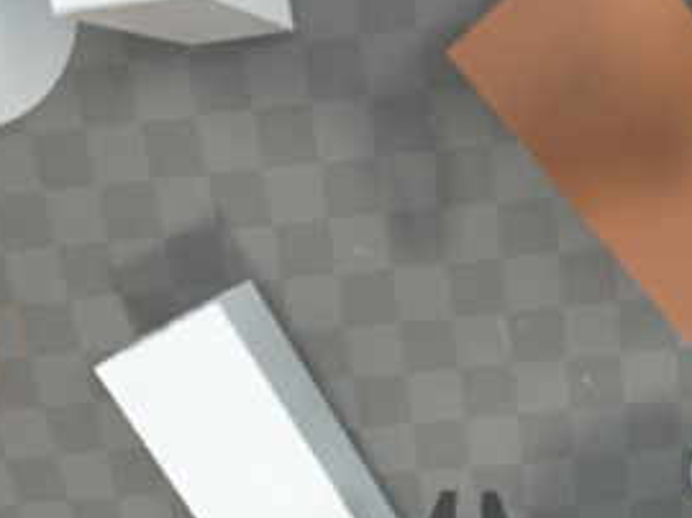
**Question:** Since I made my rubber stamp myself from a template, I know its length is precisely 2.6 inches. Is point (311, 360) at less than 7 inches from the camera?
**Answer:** No.

